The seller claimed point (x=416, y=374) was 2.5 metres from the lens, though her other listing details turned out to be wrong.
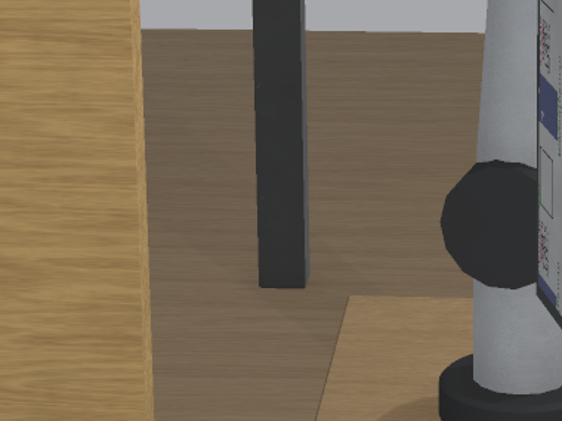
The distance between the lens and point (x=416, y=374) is 2.6 metres.
